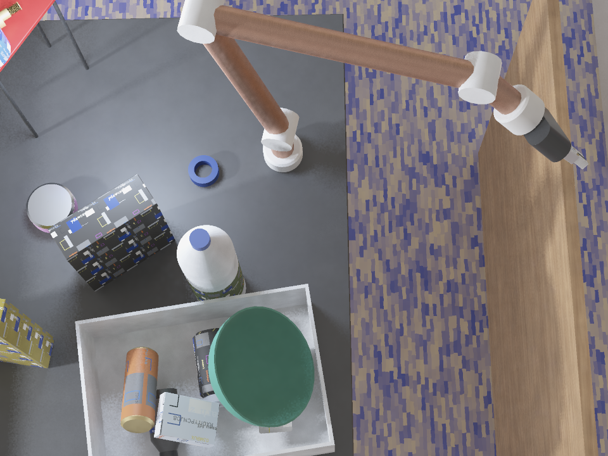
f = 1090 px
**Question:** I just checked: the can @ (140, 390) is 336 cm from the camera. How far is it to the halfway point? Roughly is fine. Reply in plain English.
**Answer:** It works out to 168 cm.

